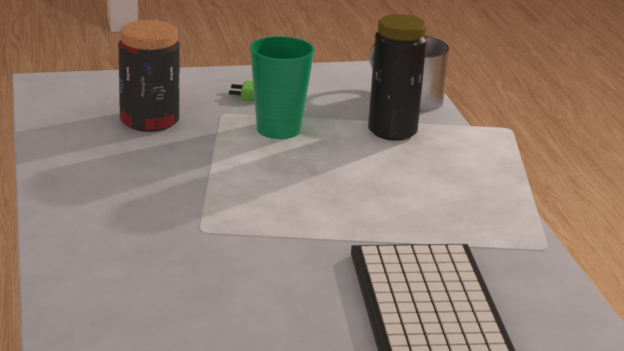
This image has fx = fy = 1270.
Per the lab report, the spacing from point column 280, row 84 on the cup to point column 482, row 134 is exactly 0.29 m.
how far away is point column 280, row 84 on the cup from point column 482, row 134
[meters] 0.29
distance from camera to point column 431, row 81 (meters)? 1.75
